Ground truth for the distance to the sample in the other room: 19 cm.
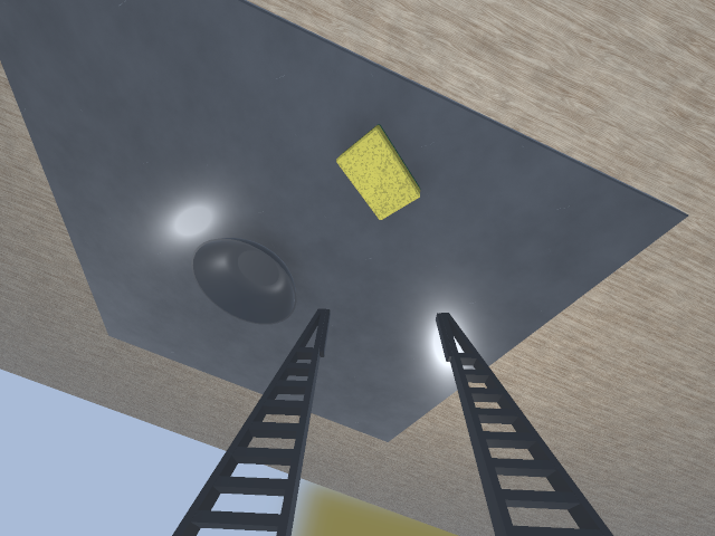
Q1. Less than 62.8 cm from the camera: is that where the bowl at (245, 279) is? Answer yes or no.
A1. Yes

